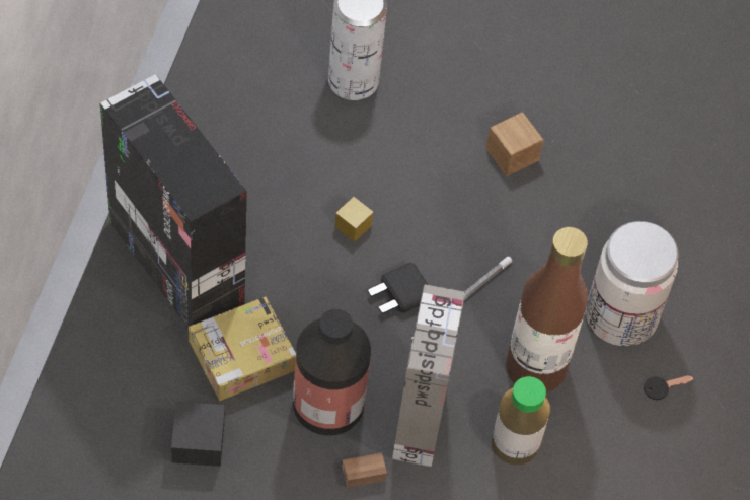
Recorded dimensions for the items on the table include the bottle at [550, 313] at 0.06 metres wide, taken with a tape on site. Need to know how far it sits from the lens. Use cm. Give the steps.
True span = 6.0 cm (from the question)
Endpoints: (521, 299), (583, 316)
Span in the image = √((583 - 521)² + (316 - 299)²) = 64 px
Focal length ≈ 2180 px
Distance from the camera = focal length · true span / span in the image = 2180 · 6.0 / 64 = 204.4 cm
